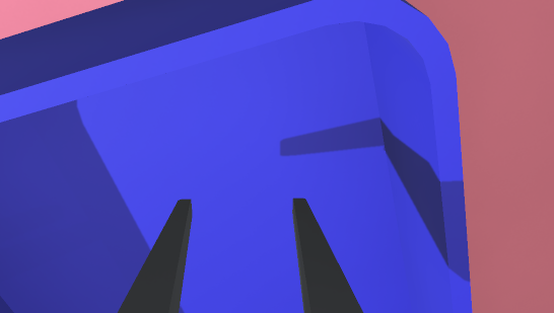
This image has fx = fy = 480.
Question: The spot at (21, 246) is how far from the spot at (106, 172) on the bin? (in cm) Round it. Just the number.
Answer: 5

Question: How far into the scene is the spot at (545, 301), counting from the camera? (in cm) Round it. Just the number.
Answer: 22

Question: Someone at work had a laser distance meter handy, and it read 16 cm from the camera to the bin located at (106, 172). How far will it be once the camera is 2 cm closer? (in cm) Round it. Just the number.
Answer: 14

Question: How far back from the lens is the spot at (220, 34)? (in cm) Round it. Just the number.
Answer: 9

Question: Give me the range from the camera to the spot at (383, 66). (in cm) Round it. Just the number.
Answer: 13

